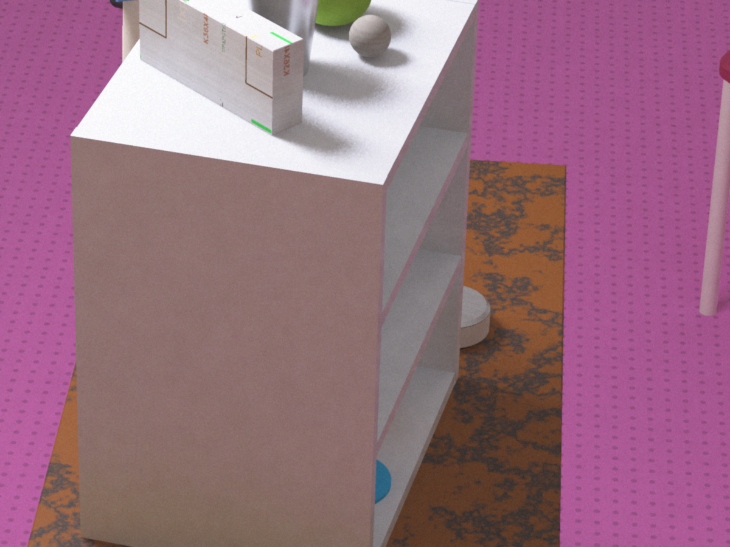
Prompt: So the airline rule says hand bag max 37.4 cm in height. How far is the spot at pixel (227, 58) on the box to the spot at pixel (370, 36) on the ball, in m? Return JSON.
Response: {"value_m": 0.16}

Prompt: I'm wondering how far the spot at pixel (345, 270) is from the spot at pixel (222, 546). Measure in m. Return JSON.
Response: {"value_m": 0.35}

